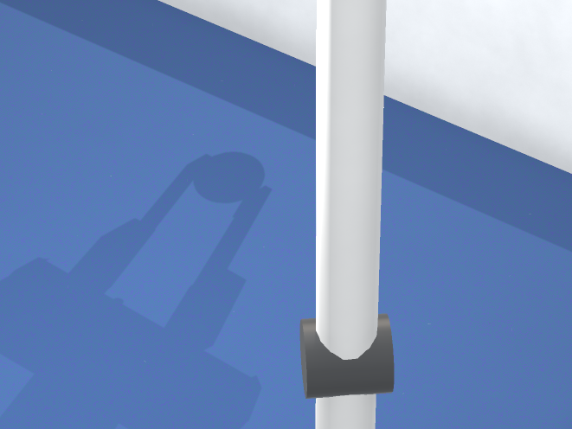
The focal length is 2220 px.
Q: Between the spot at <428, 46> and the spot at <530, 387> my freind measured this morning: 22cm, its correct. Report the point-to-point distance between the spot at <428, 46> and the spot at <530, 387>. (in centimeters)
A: 22cm
